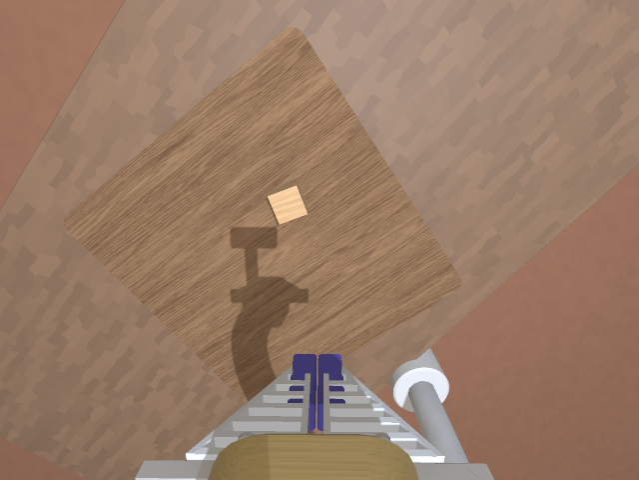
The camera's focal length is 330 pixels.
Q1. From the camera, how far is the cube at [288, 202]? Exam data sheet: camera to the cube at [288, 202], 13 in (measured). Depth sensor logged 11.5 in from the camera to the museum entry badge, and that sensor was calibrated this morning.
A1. 13 in

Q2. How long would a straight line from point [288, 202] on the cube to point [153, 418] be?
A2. 14.4 in

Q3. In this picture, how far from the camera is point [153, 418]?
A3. 18 in

